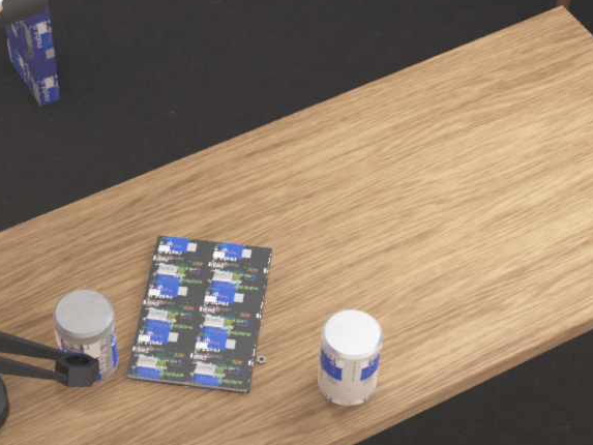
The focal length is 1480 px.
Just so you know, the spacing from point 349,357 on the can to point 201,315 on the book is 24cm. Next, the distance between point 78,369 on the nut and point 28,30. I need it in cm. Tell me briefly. It comes to 184cm.
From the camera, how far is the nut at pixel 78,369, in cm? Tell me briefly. It's 143cm away.
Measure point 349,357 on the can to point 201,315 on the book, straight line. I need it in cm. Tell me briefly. I get 24cm.
